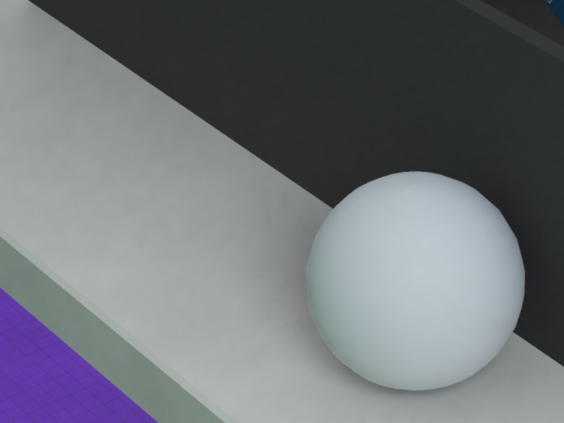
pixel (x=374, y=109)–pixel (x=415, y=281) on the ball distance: 11.6cm
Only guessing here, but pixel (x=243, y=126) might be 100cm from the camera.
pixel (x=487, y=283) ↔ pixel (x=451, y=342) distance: 2.3cm
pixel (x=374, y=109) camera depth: 97cm
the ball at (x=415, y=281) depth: 87.1cm
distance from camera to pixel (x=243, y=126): 105.4cm
